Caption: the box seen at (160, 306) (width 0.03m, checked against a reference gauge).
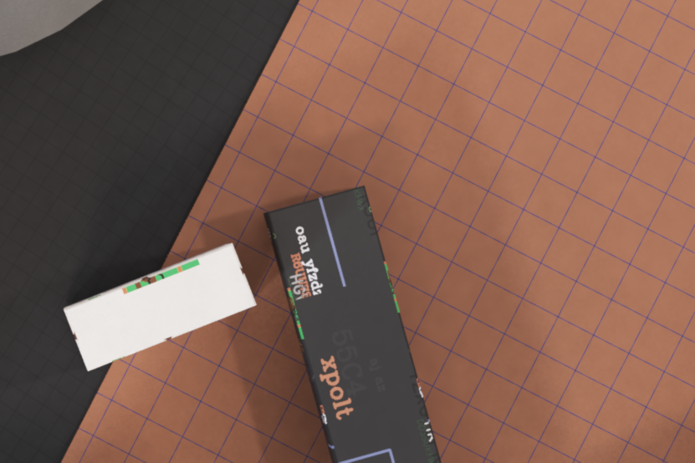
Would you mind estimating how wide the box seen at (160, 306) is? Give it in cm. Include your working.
Physical span = 3.0 cm (your figure)
There's nothing to calculate: the width is 3.0 cm.
